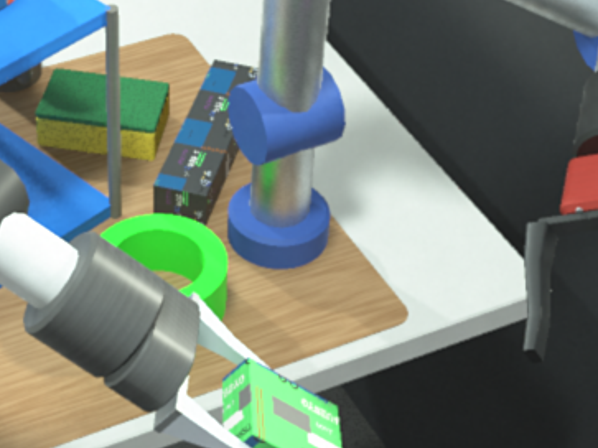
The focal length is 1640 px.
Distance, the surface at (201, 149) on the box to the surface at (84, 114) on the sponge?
My estimate is 11.5 cm.
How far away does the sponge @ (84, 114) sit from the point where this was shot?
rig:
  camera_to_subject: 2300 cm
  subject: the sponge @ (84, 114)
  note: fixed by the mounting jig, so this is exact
That 2300 cm doesn't fit this picture. I'd estimate 147.2 cm.
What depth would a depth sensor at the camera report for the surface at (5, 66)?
Looks like 122.2 cm.
